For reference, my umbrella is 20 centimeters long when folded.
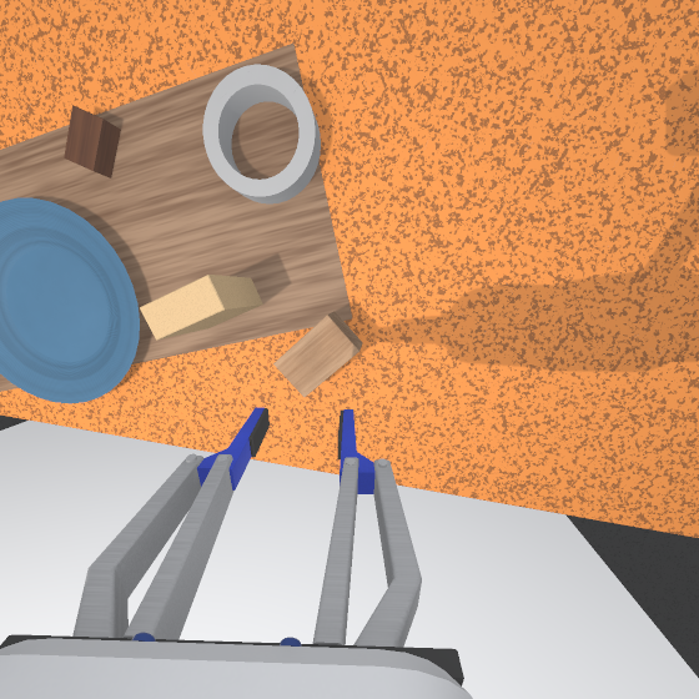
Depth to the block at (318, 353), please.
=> It's 27.5 centimeters away.
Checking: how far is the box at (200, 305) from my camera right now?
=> The depth is 24 centimeters.
